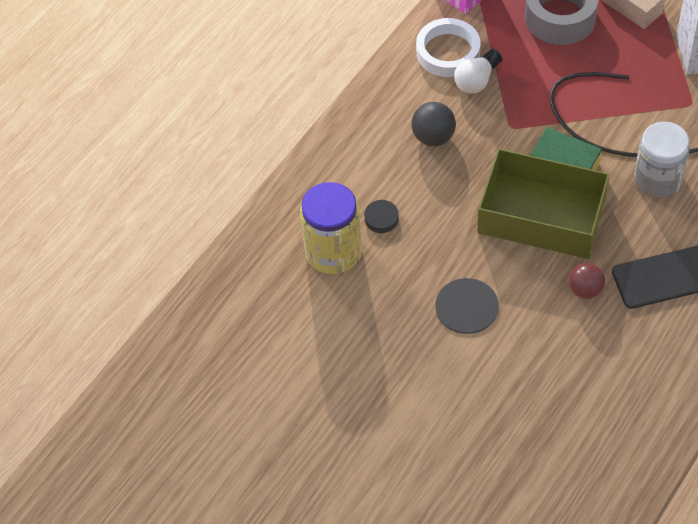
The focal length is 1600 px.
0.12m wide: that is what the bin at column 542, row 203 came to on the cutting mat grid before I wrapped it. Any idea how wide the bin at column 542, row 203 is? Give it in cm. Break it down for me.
Physical size = 12.0 cm (from the question)
There's nothing to calculate: the width is 12.0 cm.
